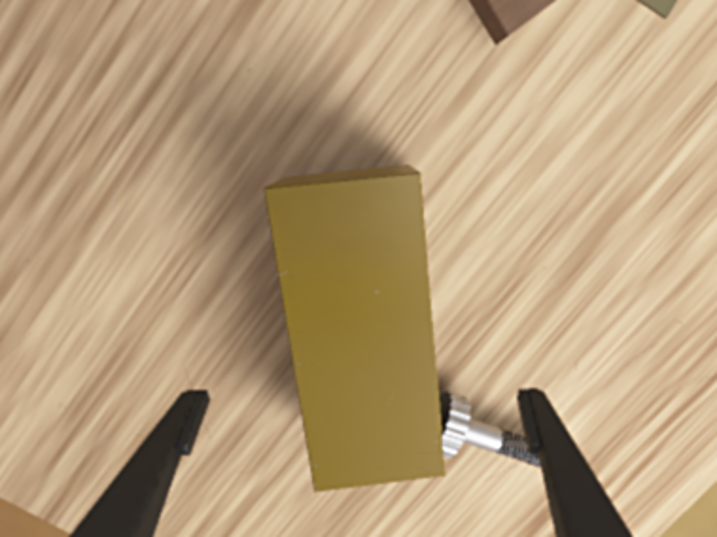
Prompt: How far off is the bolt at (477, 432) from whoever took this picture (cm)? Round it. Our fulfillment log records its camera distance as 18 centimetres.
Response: 18

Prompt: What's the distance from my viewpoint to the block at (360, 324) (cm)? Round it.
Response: 15

